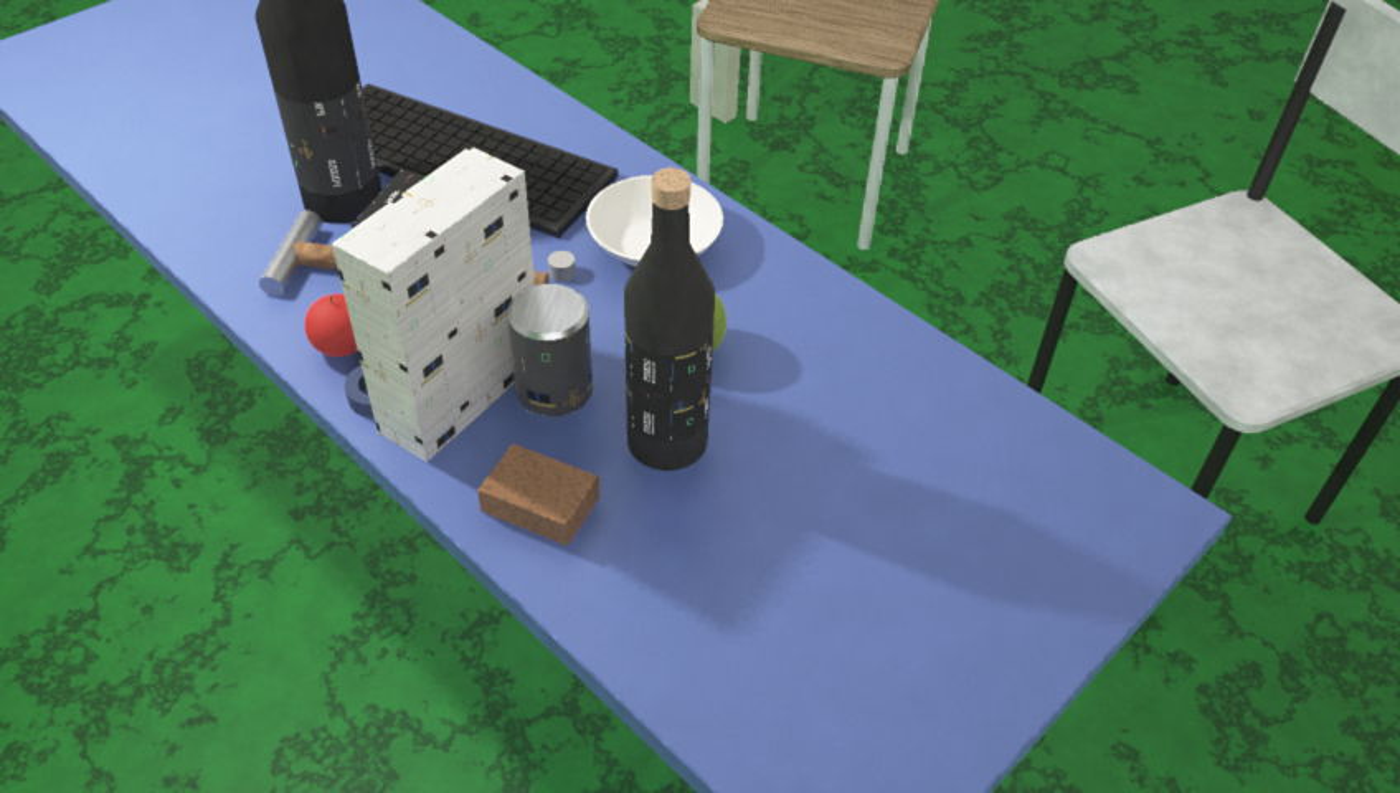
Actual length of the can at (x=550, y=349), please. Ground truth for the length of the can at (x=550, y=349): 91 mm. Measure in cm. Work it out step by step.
Physical span ≈ 9.1 cm (as stated)
Answer: 9.1 cm
